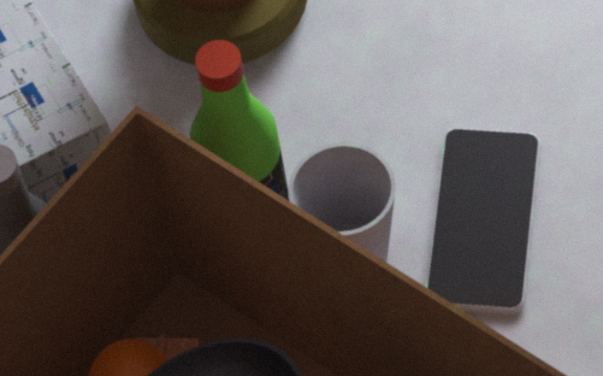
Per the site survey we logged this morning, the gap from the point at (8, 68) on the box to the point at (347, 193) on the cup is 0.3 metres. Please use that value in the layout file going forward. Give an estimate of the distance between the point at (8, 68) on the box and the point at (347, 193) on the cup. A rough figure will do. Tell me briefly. No need to estimate: it's 0.3 metres.
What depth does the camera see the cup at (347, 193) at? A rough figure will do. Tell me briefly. The depth is 2.3 metres.
